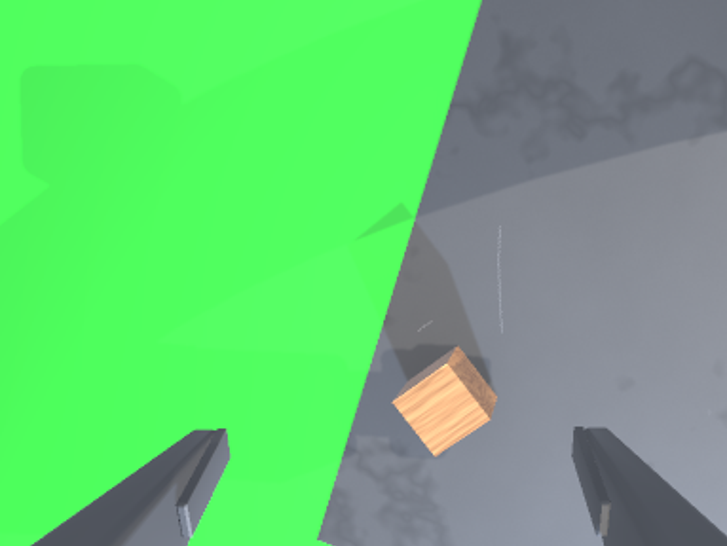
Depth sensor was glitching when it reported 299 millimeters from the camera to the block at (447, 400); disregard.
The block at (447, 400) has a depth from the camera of 215 millimeters.
